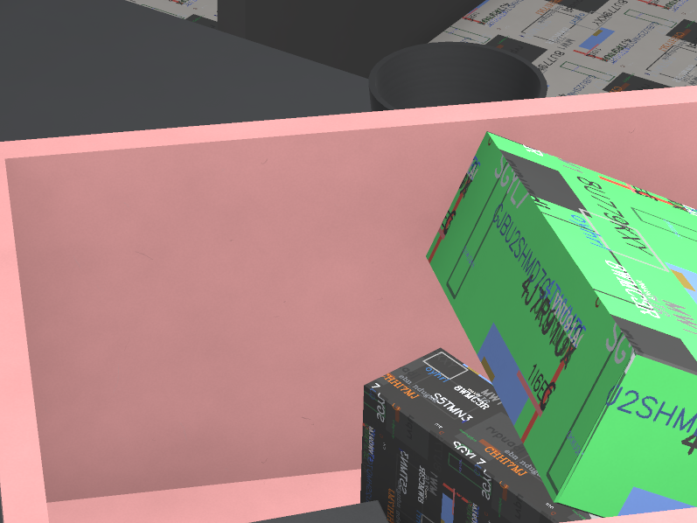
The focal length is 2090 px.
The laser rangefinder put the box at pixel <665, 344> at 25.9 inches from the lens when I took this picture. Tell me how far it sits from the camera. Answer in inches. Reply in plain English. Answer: Relative to the camera, the box at pixel <665, 344> sits at a depth of 25.9 inches.
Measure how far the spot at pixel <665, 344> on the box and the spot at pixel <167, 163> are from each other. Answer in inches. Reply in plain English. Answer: Between the spot at pixel <665, 344> on the box and the spot at pixel <167, 163>, the distance is 8.8 inches.
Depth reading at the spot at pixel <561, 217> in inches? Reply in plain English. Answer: The depth of the spot at pixel <561, 217> is 29.2 inches.
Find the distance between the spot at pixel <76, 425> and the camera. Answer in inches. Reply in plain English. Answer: The camera sees the spot at pixel <76, 425> at a depth of 33.5 inches.
